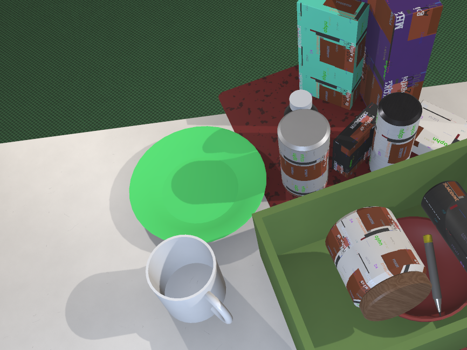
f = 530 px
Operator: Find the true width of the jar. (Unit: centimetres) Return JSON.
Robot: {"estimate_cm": 8.3}
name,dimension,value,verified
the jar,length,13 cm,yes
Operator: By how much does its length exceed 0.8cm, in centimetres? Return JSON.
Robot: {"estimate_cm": 12.2}
